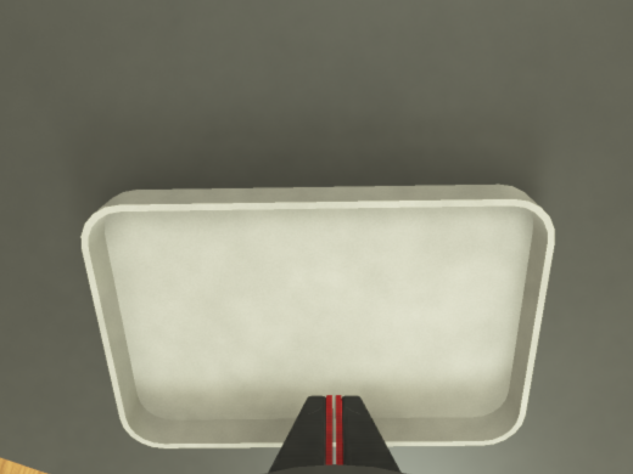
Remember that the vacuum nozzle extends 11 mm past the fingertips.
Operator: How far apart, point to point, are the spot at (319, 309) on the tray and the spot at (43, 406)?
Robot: ~156 mm
